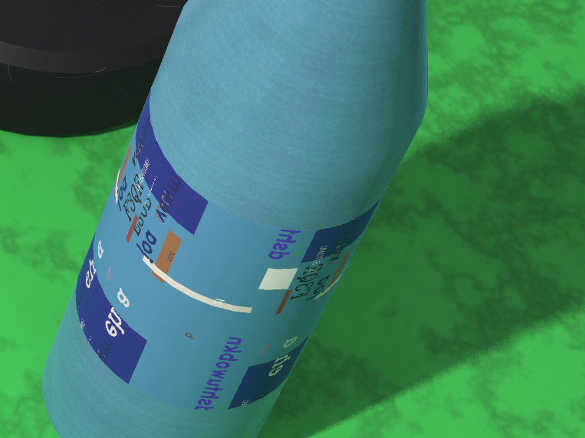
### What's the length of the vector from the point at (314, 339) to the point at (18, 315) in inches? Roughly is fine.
3

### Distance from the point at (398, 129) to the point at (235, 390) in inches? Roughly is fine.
4

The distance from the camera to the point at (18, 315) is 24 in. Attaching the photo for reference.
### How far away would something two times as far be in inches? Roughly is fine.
48

